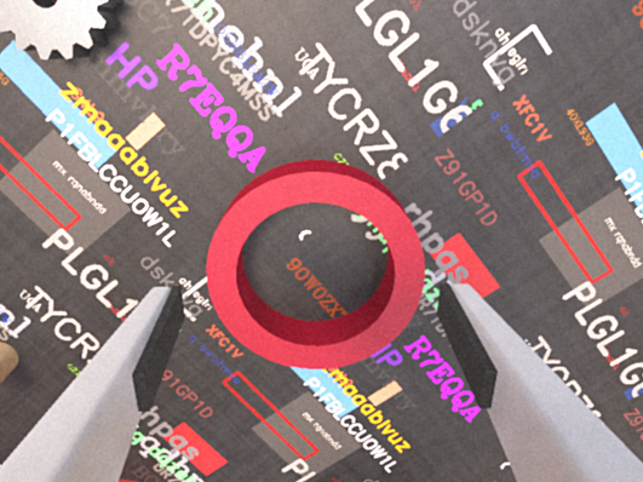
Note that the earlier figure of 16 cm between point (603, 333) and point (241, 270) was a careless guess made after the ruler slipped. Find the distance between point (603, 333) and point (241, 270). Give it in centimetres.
They're about 19.9 cm apart.

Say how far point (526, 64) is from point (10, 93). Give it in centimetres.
~23.8 cm

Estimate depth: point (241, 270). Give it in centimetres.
That's 25.7 cm.

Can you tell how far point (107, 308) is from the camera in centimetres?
27.2 cm, roughly.

